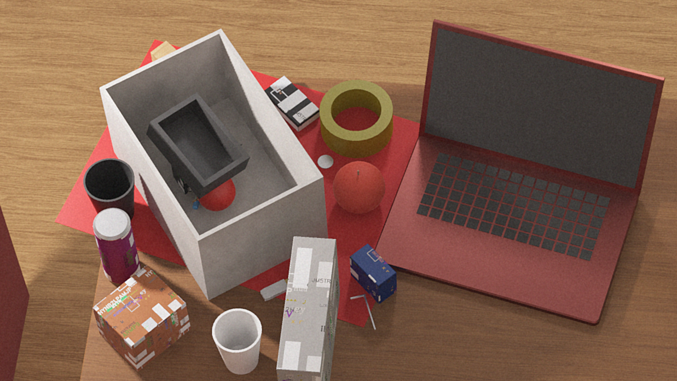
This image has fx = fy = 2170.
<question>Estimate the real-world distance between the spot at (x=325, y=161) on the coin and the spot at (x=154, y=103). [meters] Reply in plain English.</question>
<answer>It comes to 0.27 m.</answer>
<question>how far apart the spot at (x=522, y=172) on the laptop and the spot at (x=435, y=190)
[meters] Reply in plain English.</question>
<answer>Straight line: 0.13 m.</answer>
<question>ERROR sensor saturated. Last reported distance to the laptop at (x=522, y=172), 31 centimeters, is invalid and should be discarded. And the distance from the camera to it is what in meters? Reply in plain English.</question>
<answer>I'd estimate 3.21 m.</answer>
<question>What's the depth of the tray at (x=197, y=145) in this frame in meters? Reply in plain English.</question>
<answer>Somewhere near 3.17 m.</answer>
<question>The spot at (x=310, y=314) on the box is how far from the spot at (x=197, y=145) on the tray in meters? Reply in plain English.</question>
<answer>About 0.38 m, straight-line.</answer>
